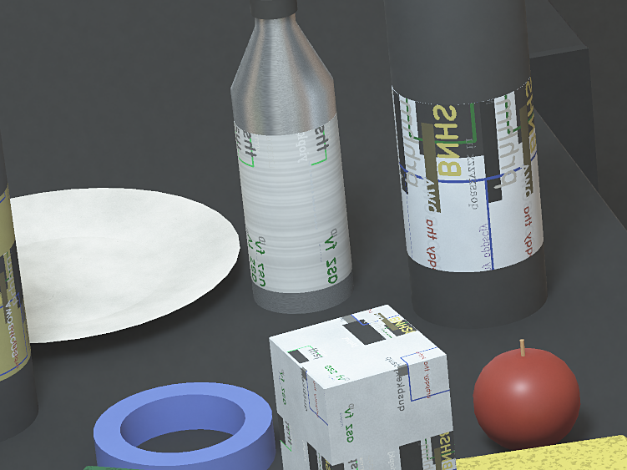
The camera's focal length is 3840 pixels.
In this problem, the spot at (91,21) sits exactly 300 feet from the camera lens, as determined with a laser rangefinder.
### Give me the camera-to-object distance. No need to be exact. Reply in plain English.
About 10 feet, going by the photo. Is 300 feet a typo?

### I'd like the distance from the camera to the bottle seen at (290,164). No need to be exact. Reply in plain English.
About 8 feet.

